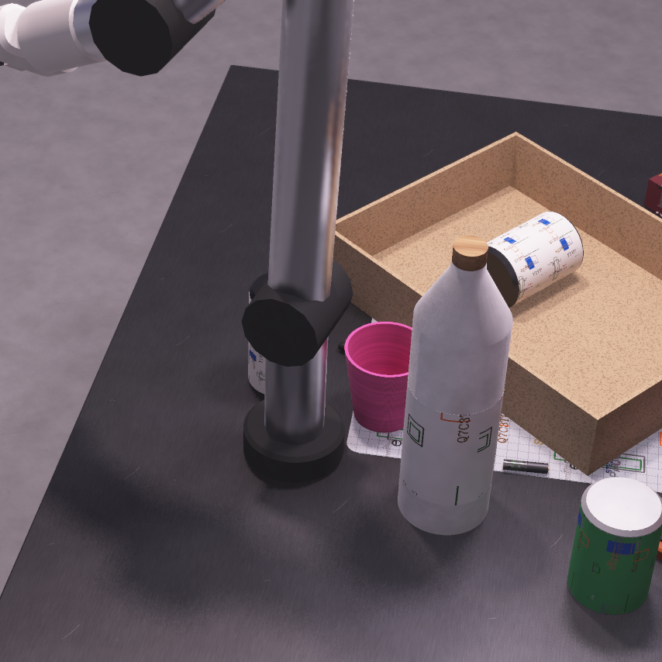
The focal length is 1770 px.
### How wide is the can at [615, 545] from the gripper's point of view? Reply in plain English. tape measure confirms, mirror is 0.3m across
The width across the can at [615, 545] works out to 0.07m.

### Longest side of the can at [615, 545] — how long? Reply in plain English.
The true length of the can at [615, 545], not its pixel size, is 0.13m.

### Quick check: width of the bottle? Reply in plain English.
The width across the bottle works out to 0.09m.

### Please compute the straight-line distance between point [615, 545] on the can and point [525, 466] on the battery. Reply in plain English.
The distance from point [615, 545] on the can to point [525, 466] on the battery is 0.21m.

